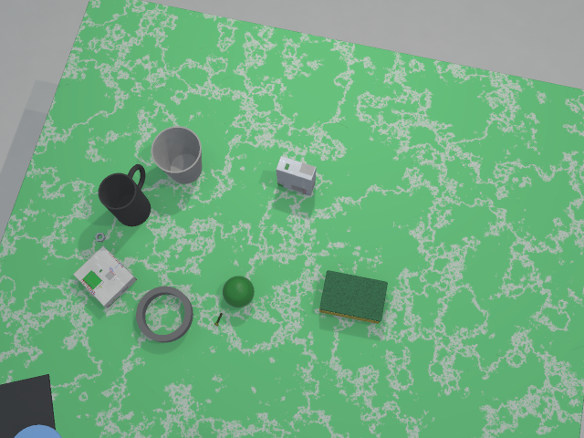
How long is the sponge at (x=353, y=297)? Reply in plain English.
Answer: The span of the sponge at (x=353, y=297) along its longest direction is 10.7 cm.
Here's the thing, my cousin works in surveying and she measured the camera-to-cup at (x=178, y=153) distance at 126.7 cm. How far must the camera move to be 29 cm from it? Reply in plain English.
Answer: That comes to 97.7 cm.
